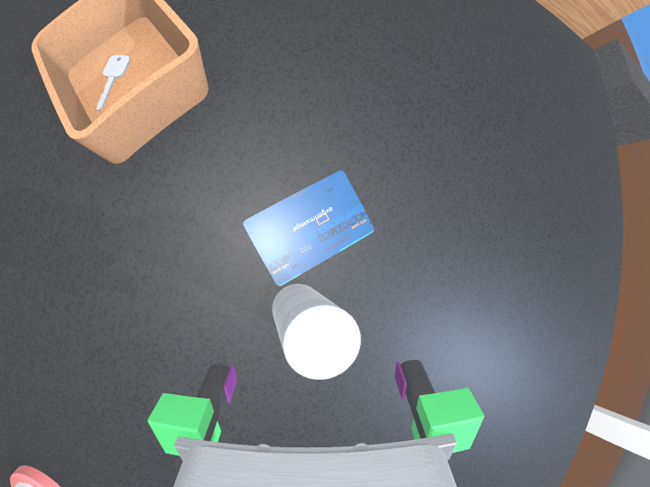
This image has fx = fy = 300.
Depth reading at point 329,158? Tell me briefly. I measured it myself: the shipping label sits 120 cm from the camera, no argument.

Depth: 22.7 cm.

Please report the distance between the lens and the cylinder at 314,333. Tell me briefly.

It's about 13.6 cm away.

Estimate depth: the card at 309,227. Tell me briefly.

I'd say 22.2 cm.

